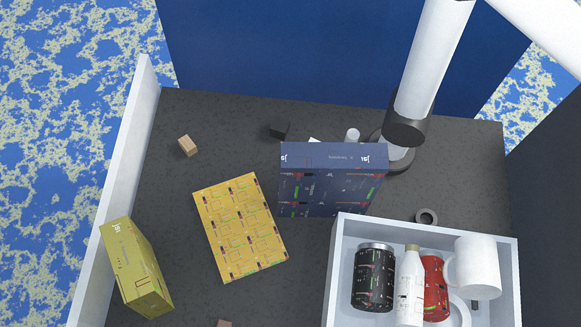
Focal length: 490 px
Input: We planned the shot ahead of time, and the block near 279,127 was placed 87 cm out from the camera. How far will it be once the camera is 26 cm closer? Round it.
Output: Going by the figure you gave, it's 61 cm.
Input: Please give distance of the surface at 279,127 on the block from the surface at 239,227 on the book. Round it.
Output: It comes to 19 cm.
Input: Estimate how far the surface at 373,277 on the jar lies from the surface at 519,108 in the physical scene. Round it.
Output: Straight line: 116 cm.
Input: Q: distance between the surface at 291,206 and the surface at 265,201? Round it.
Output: 6 cm
